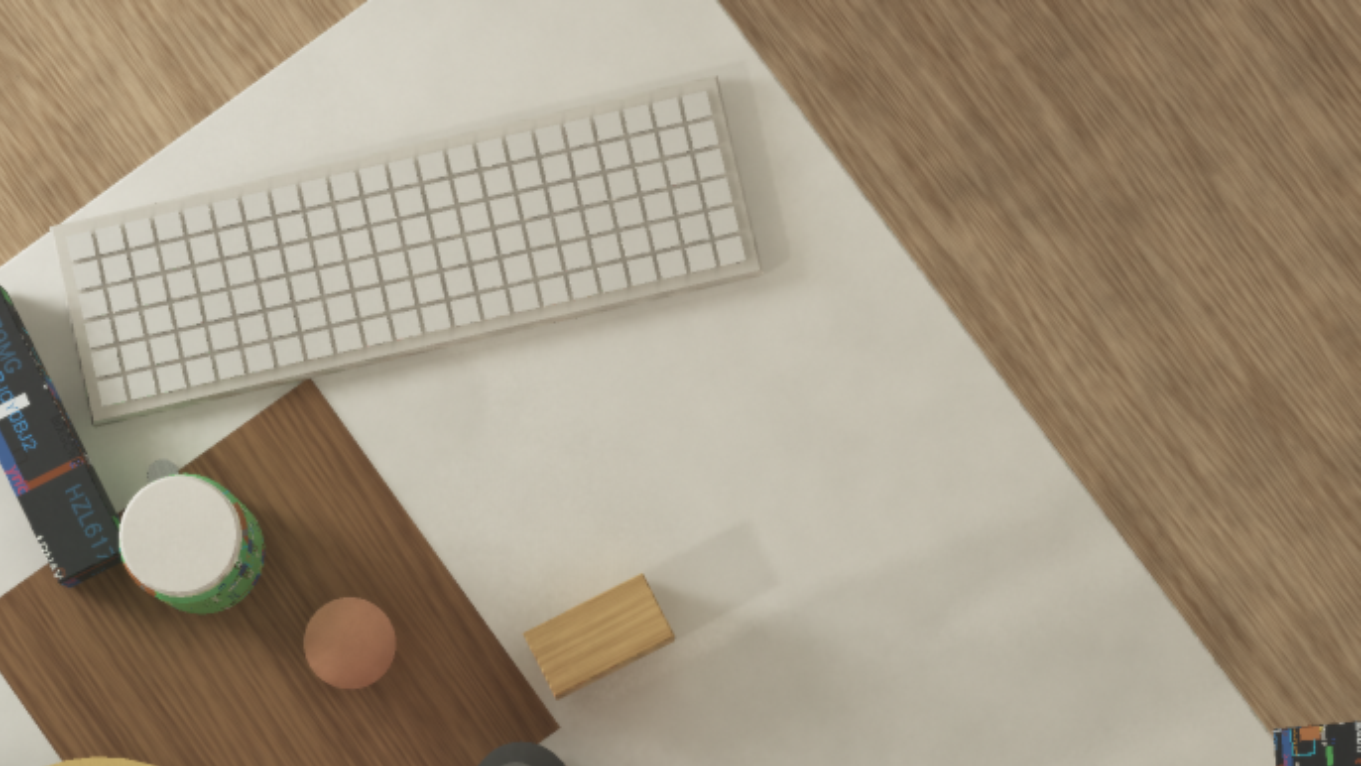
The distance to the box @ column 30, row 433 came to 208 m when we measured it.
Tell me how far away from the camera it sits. It looks closer to 208 centimeters, so I'd double-check that 208 m.
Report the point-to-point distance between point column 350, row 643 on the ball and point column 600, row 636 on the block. 15 centimeters
